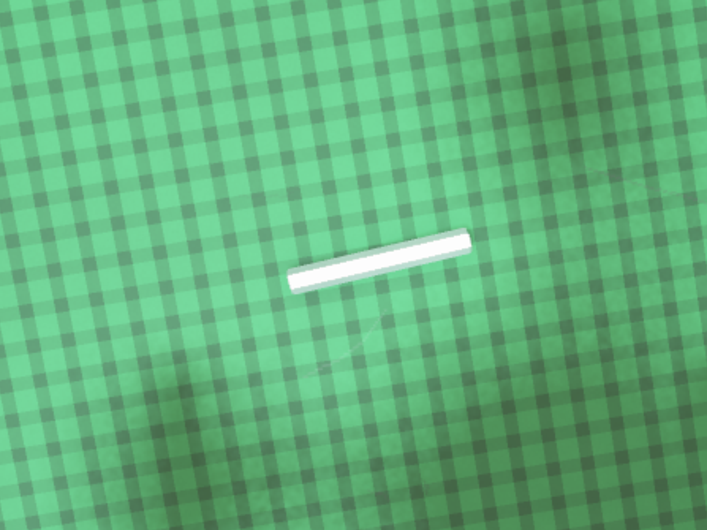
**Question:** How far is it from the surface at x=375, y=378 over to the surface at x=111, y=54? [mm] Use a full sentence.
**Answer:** Going straight from the surface at x=375, y=378 to the surface at x=111, y=54 covers 94 mm.

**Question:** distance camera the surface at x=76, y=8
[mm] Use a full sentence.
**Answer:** Seen from the camera, the surface at x=76, y=8 lies at a depth of 193 mm.

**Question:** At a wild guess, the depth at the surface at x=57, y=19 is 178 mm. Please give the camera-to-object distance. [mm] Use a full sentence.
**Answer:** Relative to the camera, the surface at x=57, y=19 sits at a depth of 193 mm.

